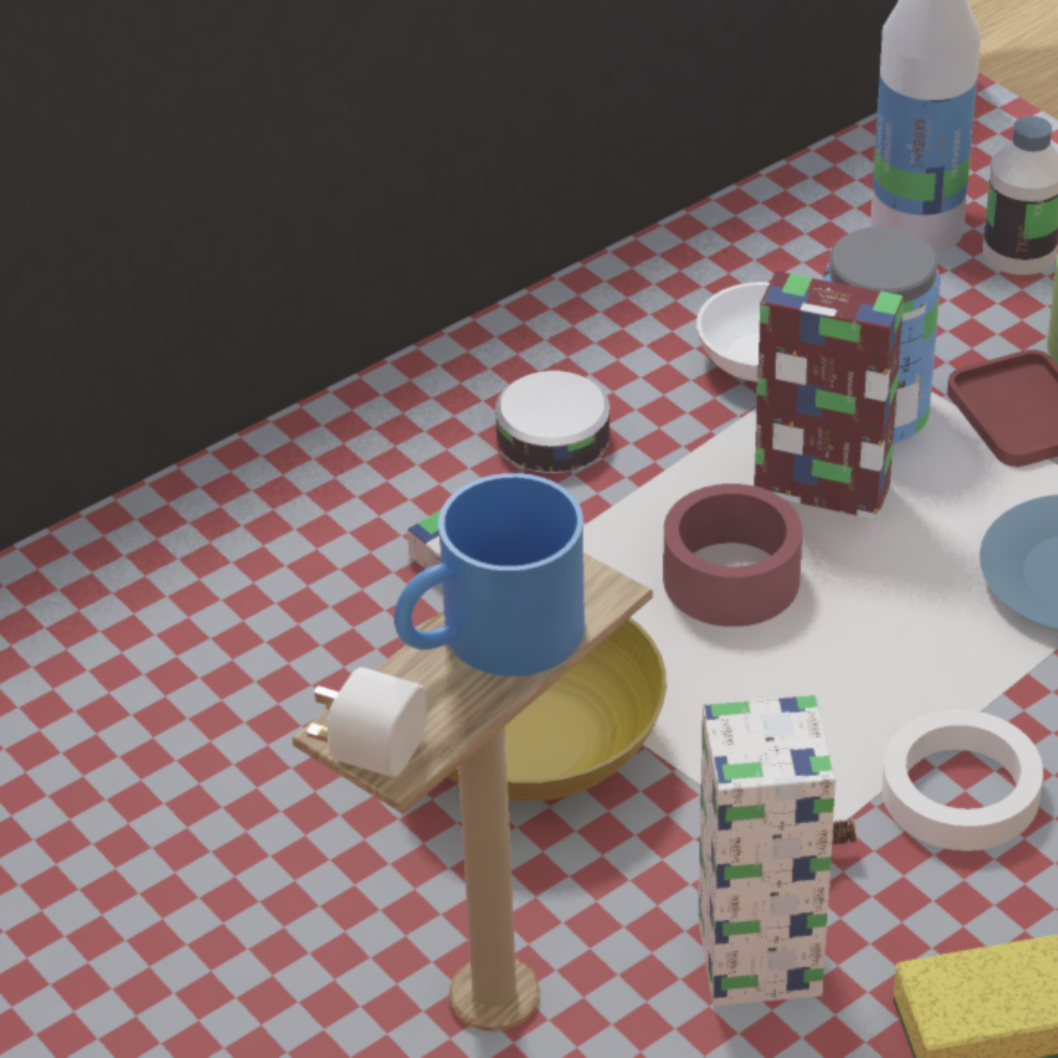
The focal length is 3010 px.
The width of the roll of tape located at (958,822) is 0.1 m.
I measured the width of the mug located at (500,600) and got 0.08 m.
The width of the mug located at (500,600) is 0.08 m.
